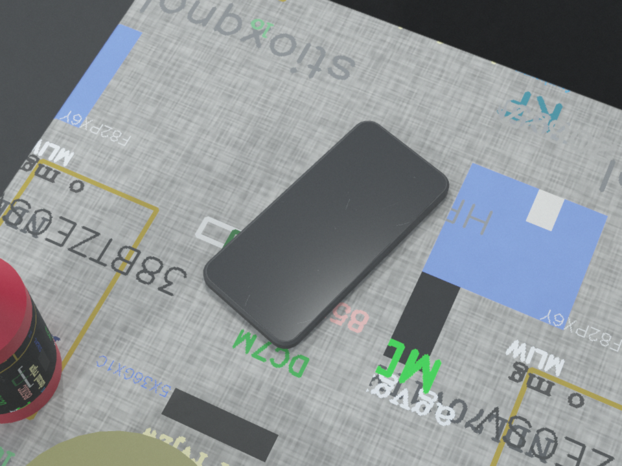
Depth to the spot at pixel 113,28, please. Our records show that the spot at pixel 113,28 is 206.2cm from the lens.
206.2cm.

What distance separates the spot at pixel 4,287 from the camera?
58.8cm.

